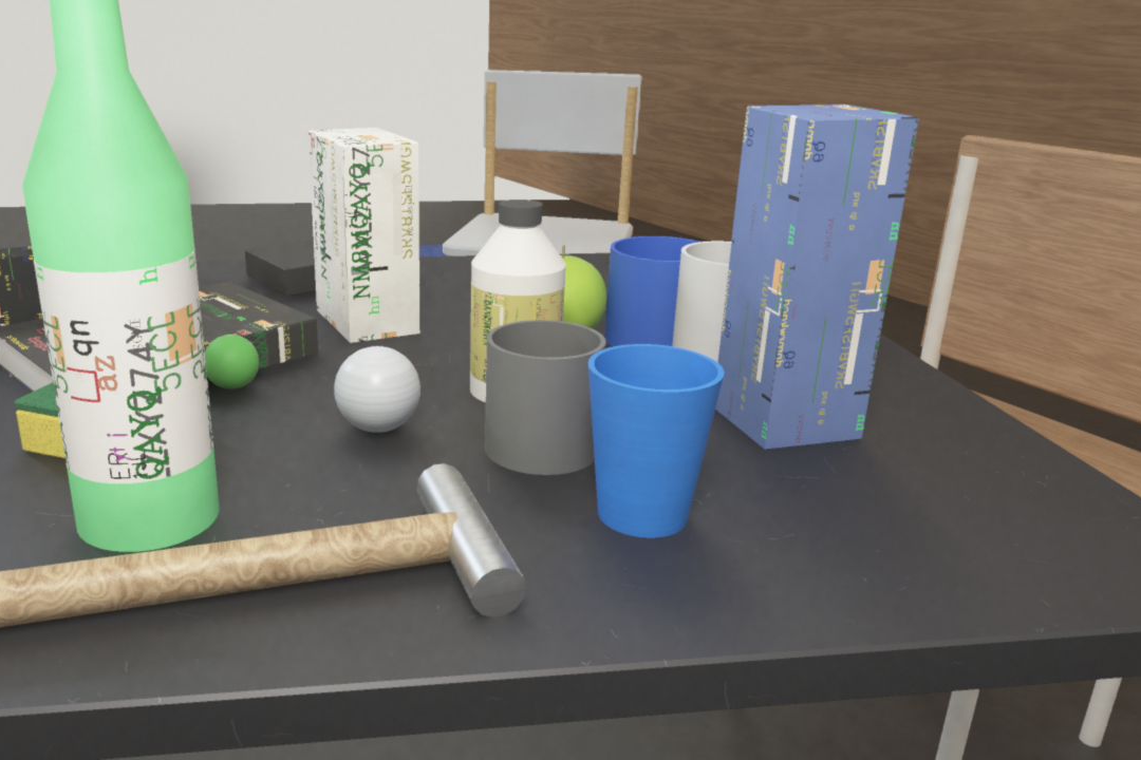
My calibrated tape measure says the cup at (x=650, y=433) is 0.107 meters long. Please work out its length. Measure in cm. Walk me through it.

True size ≈ 10.7 cm, as given
No estimate is needed, so the answer is 10.7 cm.
